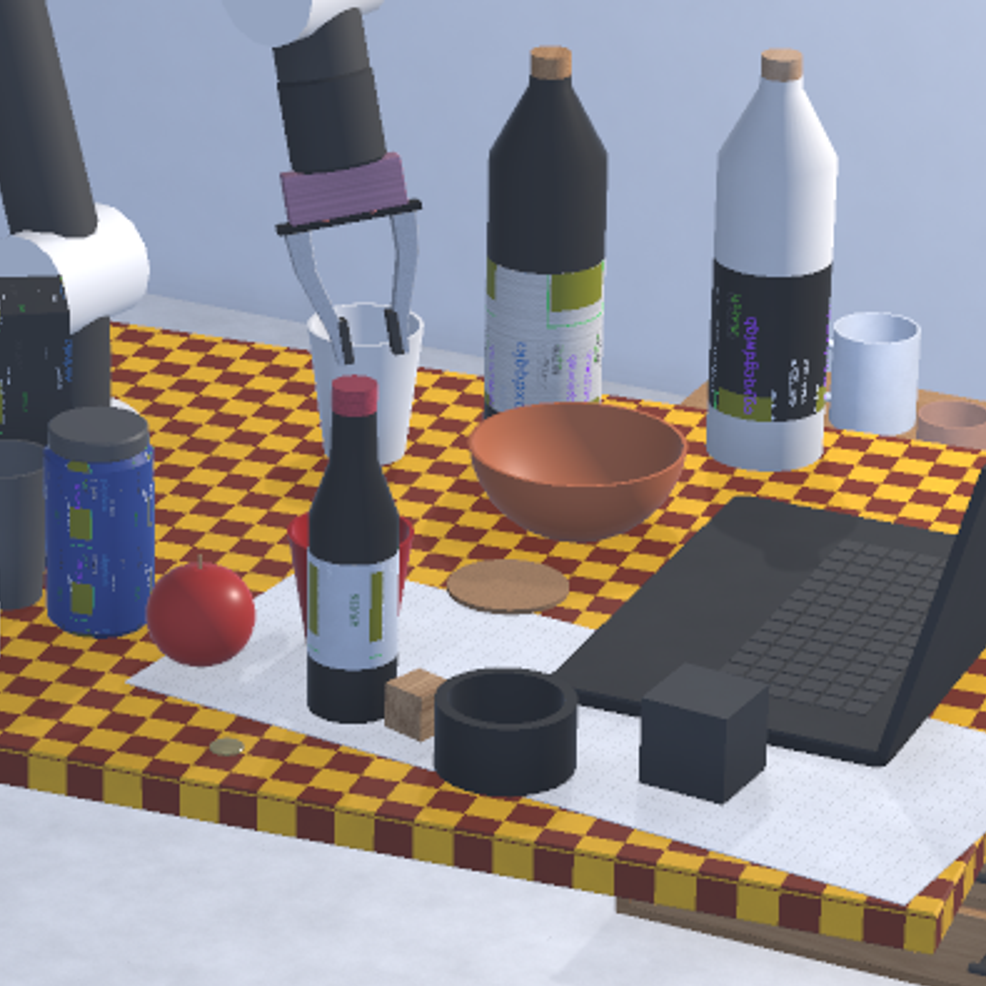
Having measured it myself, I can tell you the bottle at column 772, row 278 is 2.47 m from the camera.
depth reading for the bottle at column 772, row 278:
2.47 m
